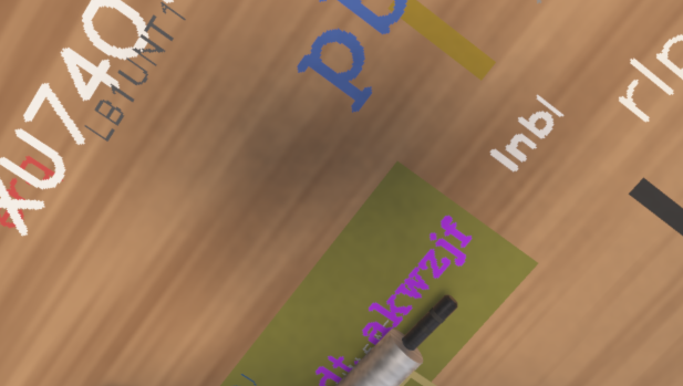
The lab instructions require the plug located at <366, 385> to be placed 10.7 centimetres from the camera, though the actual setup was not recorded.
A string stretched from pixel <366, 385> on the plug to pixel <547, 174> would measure 5.6 centimetres.
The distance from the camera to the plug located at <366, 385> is 12.5 centimetres.
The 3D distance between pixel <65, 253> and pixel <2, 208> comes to 1.5 centimetres.
